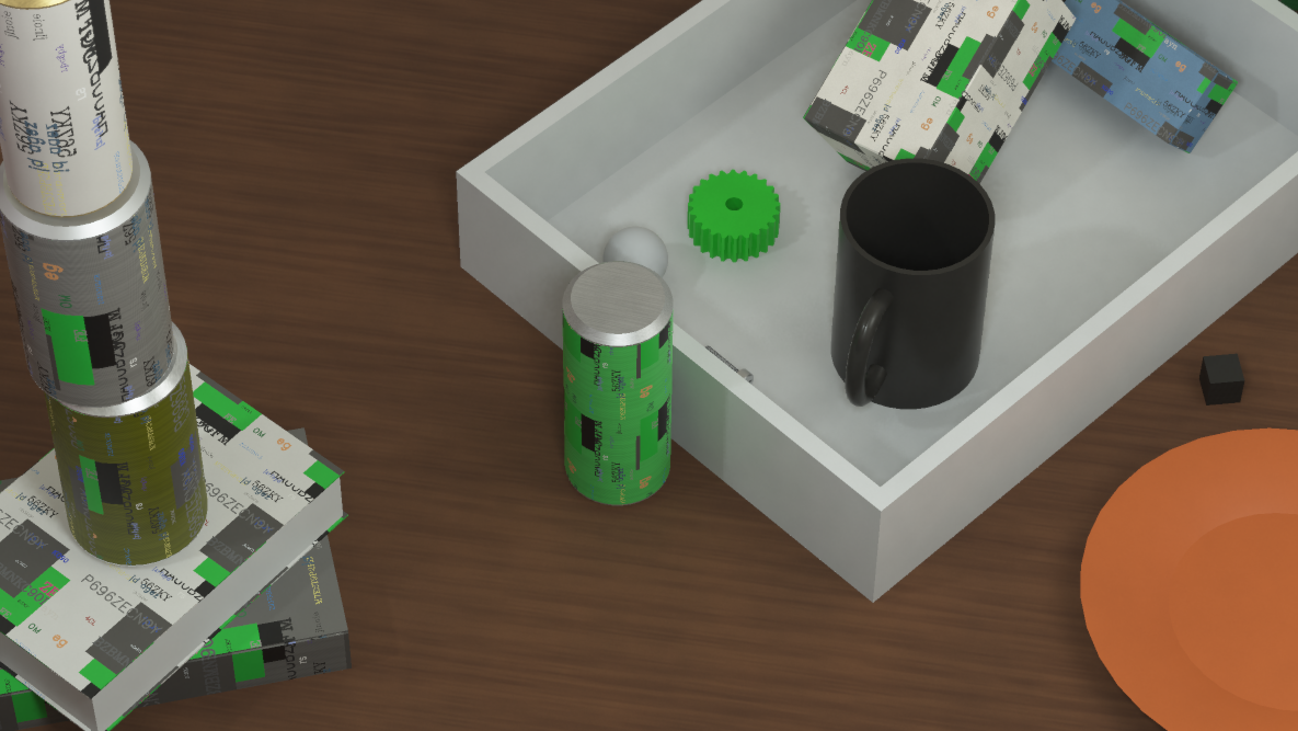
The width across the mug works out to 0.08 m.
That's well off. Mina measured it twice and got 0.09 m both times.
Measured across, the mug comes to 0.09 m.
